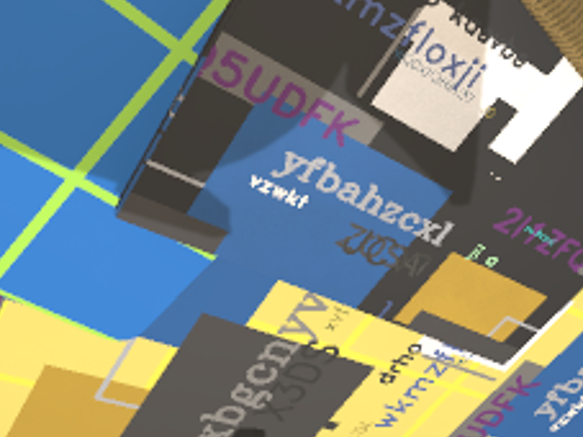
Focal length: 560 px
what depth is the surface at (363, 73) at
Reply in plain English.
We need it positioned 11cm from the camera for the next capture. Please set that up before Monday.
Estimated at 13.8cm.
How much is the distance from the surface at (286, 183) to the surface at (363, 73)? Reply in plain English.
Straight line: 3.8cm.
